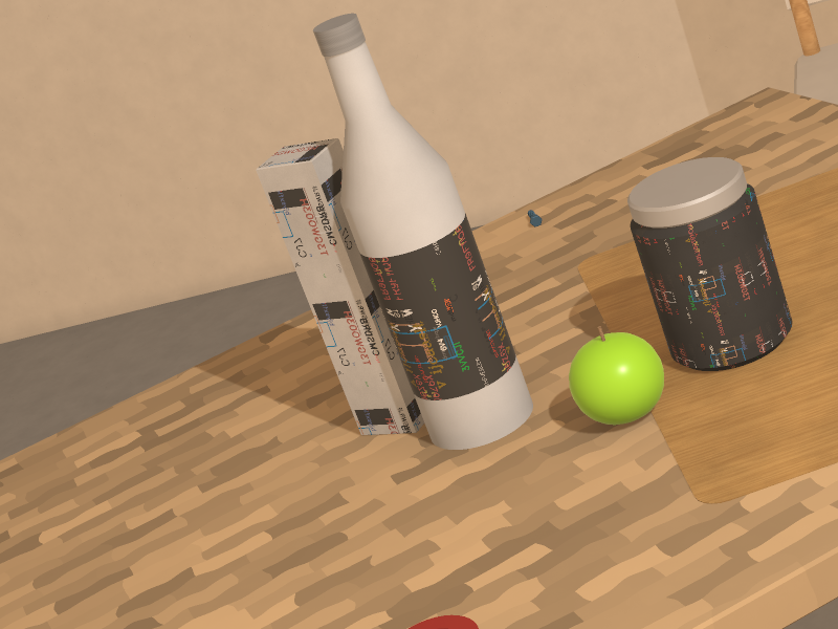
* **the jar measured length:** 0.14 metres.
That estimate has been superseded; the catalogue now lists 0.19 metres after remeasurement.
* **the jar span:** 0.19 metres.
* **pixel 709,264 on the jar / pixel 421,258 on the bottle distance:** 0.25 metres.
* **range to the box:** 1.74 metres.
